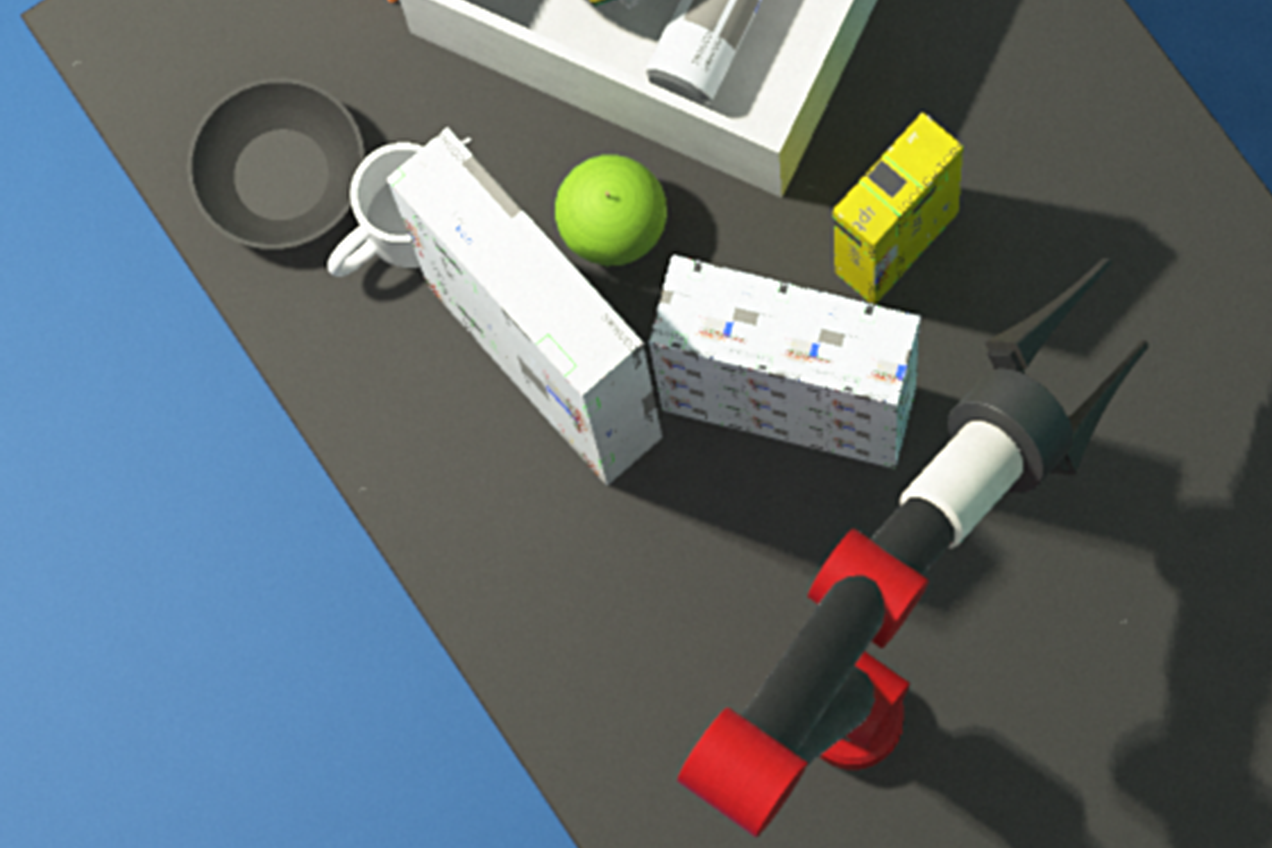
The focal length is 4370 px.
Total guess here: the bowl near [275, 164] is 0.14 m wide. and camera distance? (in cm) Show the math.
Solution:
Physical span ≈ 12.3 cm
Opposite edges: (189, 164), (361, 164)
Apparent span = 361 - 189 = 172 px
Depth = focal length · physical span / apparent span = 4370 · 12.3 / 172 = 312.5 cm
